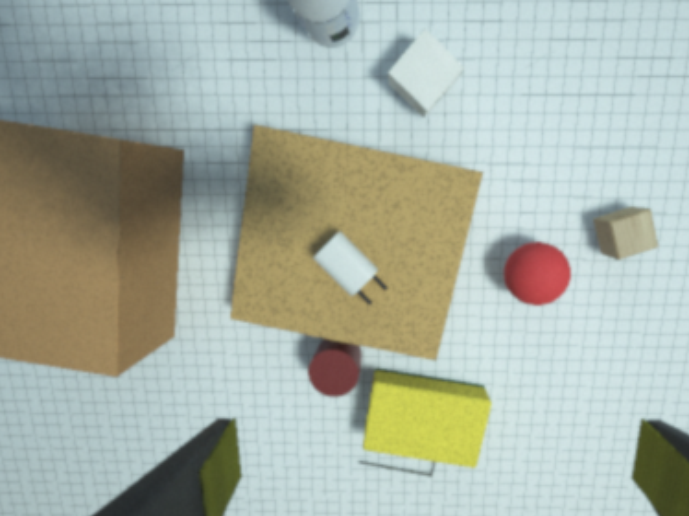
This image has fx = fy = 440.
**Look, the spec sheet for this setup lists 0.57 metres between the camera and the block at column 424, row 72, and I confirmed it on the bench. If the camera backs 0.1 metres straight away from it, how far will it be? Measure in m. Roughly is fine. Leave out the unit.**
0.67

